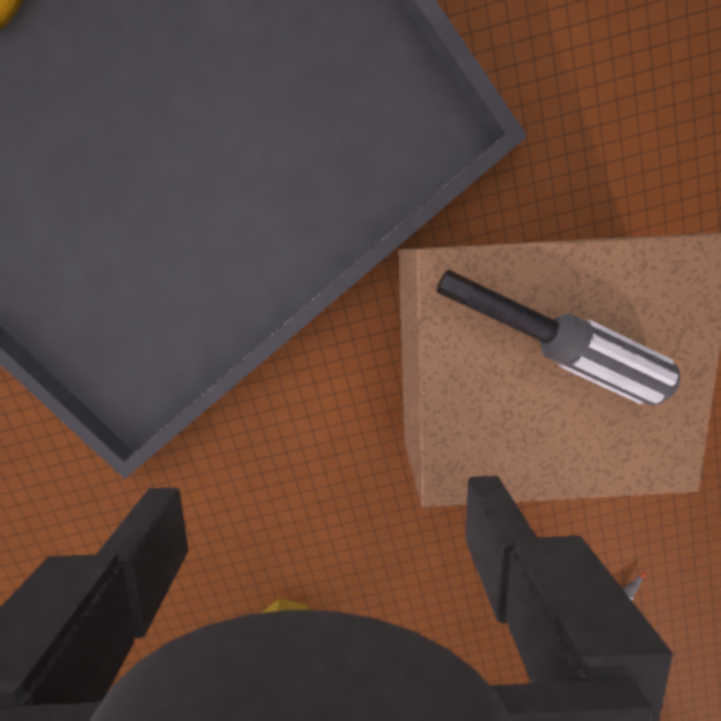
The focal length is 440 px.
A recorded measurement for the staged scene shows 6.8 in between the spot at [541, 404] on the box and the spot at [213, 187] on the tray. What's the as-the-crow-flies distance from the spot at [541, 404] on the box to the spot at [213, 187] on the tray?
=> 6.8 in
